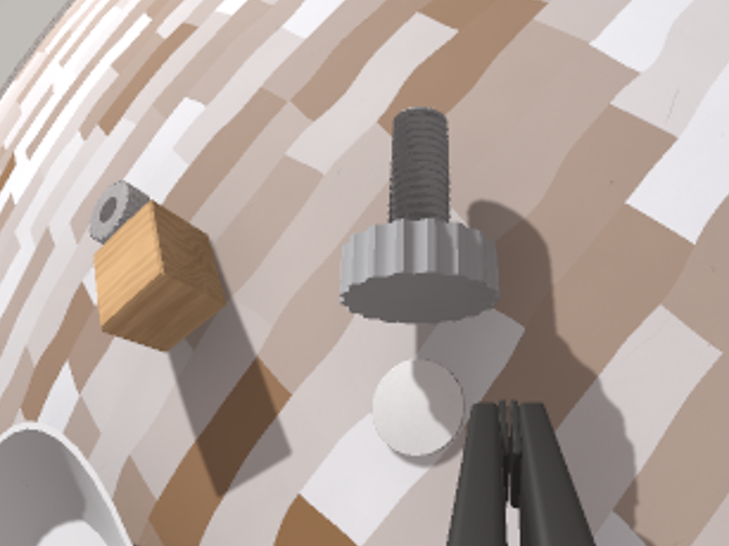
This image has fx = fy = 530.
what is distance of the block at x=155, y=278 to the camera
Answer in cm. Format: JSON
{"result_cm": 15}

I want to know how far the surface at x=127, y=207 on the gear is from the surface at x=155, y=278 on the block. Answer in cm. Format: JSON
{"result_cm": 7}

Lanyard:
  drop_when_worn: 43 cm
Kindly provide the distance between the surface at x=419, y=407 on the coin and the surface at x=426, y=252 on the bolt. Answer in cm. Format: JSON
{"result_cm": 5}

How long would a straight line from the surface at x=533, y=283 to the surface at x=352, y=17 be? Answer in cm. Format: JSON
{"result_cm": 14}

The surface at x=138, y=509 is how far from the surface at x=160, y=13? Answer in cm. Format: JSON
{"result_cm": 28}

